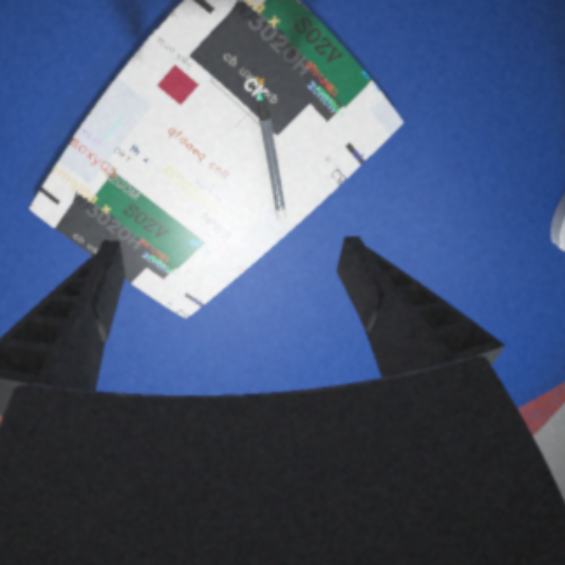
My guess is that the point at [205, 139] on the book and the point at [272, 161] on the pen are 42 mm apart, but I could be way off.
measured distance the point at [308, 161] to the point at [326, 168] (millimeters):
14
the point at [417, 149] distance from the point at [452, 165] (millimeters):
43
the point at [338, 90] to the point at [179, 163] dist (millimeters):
116
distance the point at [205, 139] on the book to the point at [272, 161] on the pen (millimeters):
45
